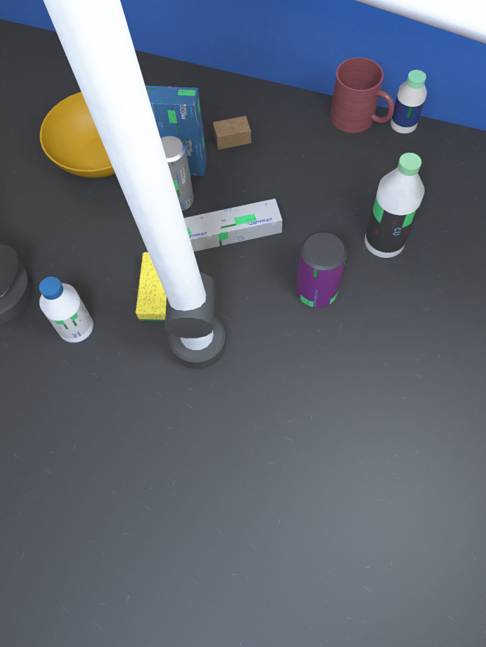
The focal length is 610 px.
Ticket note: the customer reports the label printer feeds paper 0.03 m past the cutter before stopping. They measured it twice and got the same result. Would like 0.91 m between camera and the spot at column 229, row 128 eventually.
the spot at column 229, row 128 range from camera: 1.09 m.
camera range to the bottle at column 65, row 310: 0.86 m.
